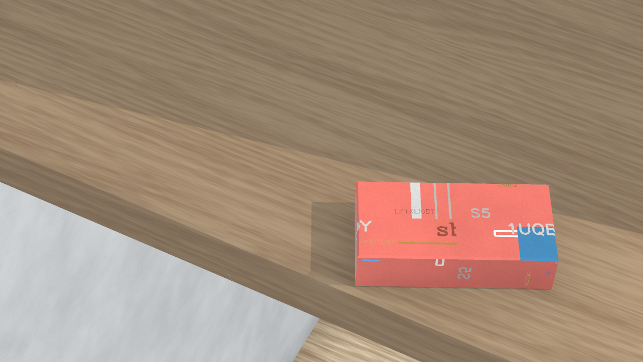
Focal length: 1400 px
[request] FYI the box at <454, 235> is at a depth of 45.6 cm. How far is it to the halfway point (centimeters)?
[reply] That comes to 22.8 cm.
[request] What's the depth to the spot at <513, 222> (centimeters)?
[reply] 46 cm.
